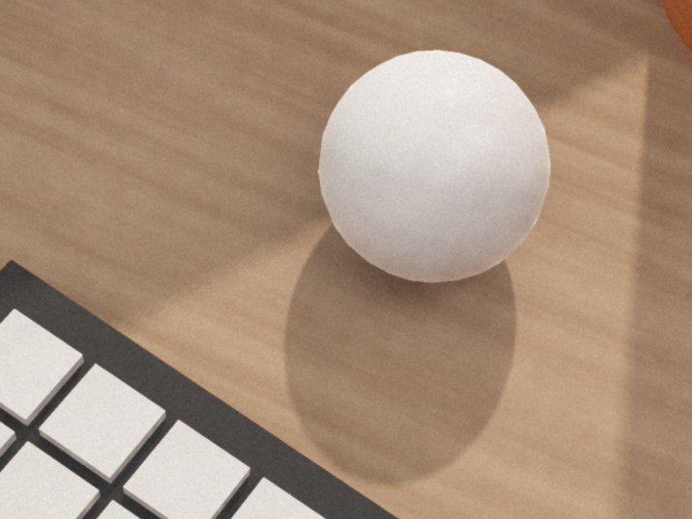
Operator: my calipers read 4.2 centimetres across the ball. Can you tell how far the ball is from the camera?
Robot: 28 centimetres.
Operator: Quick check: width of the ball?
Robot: 4.2 centimetres.
